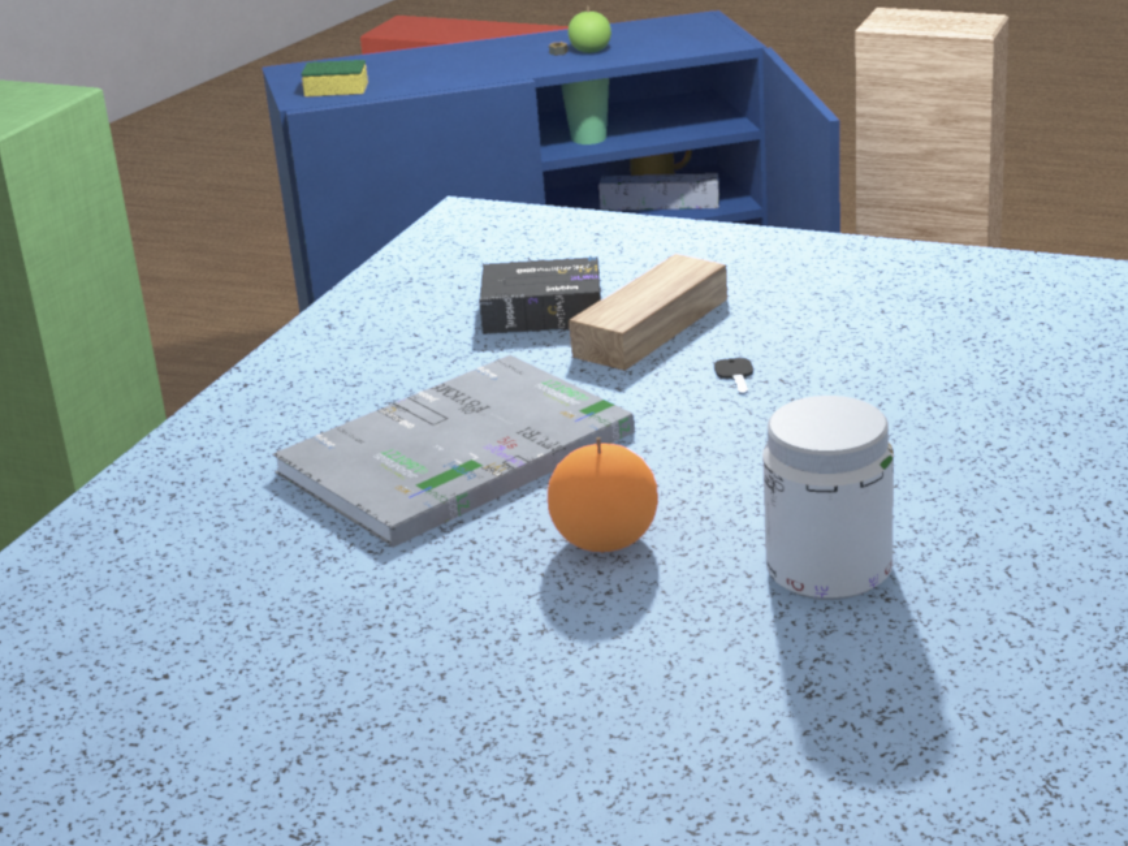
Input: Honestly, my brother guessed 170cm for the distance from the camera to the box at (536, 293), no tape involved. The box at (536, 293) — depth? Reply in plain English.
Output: The camera is separated from the box at (536, 293) by 138cm.
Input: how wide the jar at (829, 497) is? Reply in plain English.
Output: The physical width of the jar at (829, 497) comes out to 7.3cm.
